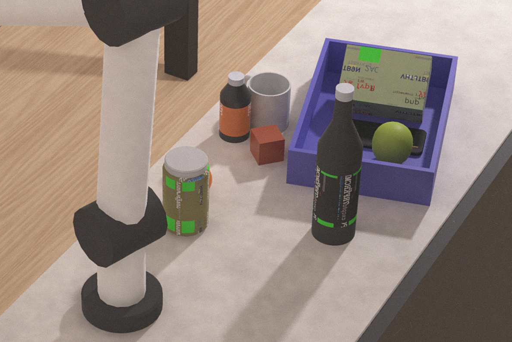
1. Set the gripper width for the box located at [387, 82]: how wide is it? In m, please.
0.16m
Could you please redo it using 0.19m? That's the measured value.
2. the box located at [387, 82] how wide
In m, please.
0.19m
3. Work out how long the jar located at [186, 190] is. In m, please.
0.18m
